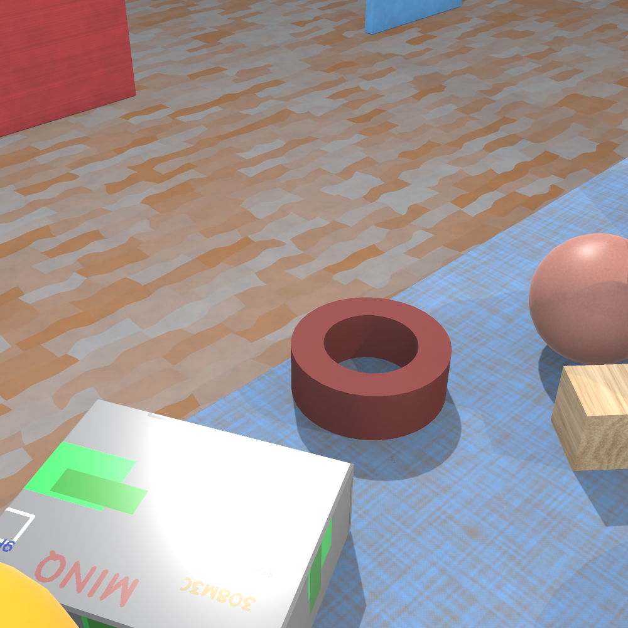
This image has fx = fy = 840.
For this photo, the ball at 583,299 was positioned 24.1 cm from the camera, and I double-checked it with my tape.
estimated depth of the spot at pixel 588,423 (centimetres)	21.8
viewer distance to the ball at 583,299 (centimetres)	24.1
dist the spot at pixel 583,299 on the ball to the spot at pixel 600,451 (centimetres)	4.4
